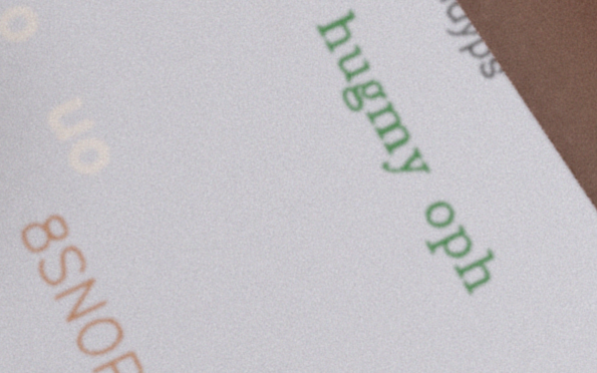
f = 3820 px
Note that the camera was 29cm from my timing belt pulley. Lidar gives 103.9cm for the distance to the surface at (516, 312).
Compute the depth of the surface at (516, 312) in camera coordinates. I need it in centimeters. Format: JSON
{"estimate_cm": 103.9}

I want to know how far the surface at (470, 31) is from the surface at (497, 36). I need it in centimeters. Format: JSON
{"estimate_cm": 43.6}

